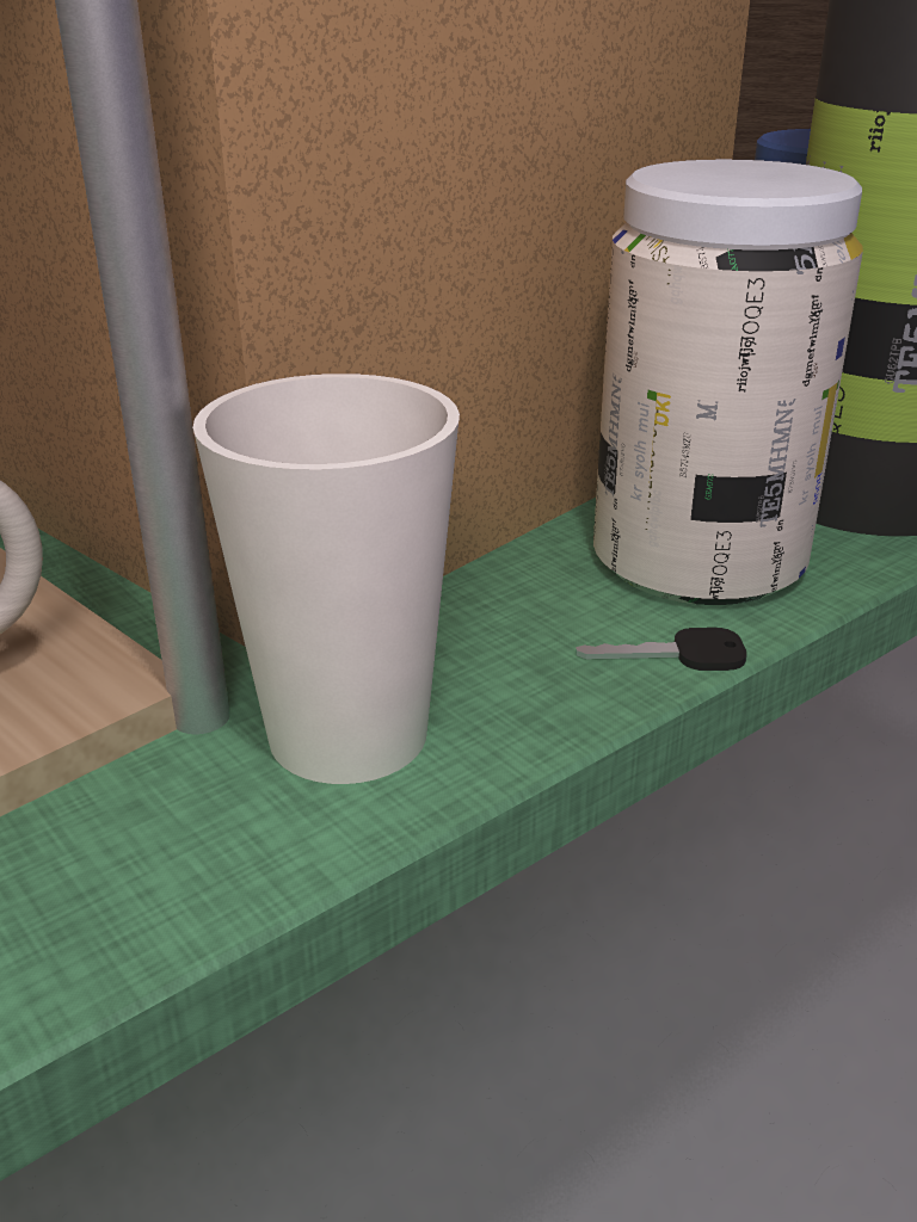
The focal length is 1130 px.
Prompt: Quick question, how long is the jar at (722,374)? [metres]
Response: 0.152 m.

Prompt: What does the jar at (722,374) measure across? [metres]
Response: 0.077 m.

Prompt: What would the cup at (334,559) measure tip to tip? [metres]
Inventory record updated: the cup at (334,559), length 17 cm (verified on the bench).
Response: 0.17 m.

